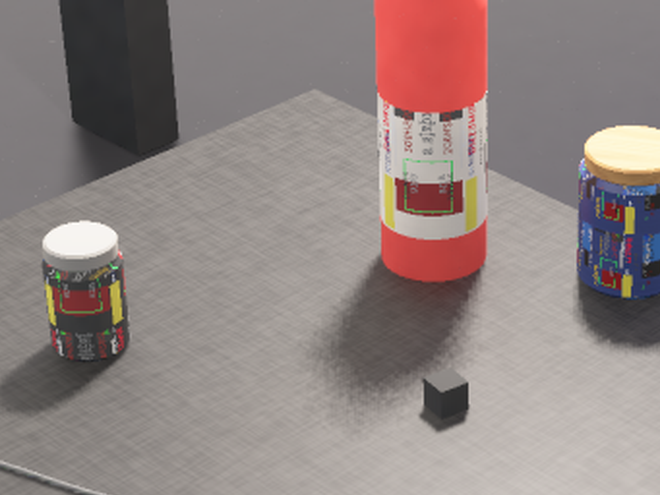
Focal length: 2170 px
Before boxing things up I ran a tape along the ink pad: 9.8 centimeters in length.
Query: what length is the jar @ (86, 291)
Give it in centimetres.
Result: 11
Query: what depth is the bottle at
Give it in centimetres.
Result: 171
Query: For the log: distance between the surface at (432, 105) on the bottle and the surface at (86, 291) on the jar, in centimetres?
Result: 30
